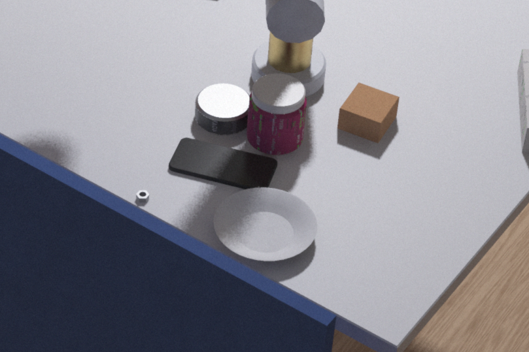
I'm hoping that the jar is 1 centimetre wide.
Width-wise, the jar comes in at 8 centimetres.
